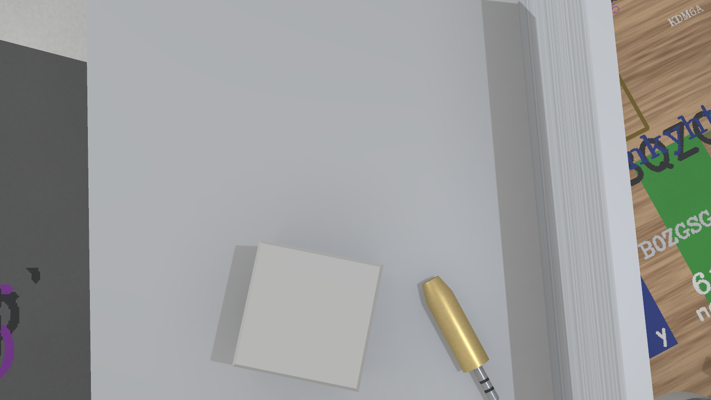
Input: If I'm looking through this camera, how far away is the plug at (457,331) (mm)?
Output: 253 mm
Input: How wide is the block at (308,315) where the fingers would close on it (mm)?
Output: 39 mm
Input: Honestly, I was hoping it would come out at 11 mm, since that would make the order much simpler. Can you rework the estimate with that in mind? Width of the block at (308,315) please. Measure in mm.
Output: 39 mm
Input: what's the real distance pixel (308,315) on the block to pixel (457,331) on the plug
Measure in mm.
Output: 59 mm
